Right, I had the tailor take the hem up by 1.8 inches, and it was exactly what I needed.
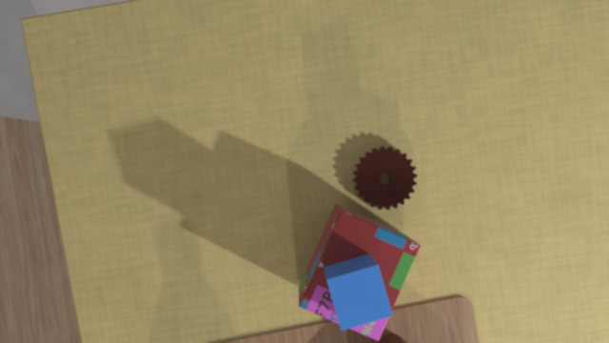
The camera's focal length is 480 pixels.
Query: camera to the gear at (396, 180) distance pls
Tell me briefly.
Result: 15.8 inches.
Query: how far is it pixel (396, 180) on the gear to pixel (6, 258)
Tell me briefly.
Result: Just about 29 inches.
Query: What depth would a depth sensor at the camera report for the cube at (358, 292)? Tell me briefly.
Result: Around 12.6 inches.
